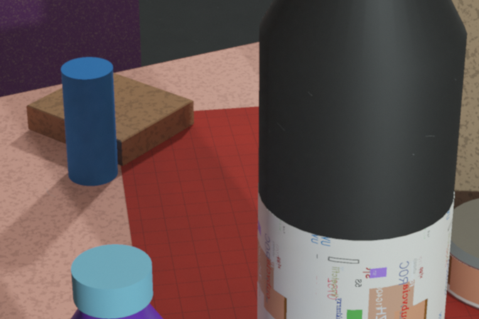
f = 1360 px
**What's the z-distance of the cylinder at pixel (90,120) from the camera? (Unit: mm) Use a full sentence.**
The camera is separated from the cylinder at pixel (90,120) by 887 mm.

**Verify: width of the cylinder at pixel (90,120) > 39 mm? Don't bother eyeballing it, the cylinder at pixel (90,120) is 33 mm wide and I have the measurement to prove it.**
no

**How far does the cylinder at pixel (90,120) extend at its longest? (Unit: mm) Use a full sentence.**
The true length of the cylinder at pixel (90,120), not its pixel size, is 87 mm.

